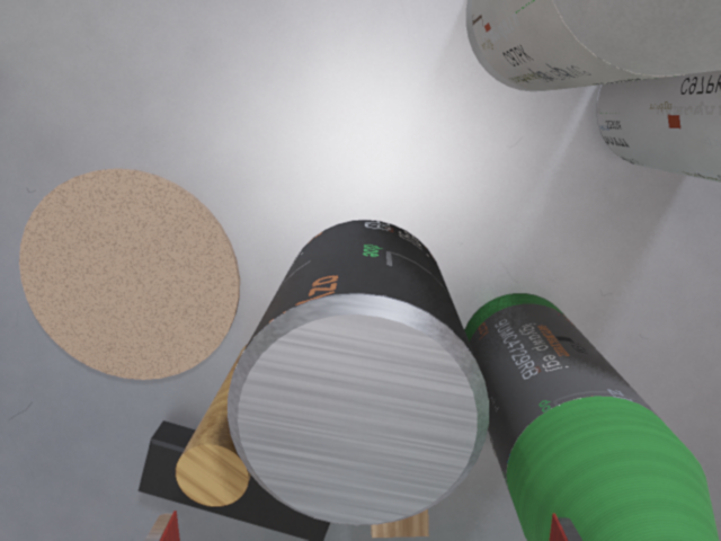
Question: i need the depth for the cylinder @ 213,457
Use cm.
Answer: 17.9

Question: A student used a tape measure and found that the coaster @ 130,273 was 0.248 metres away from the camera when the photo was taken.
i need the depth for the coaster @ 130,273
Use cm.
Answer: 24.8

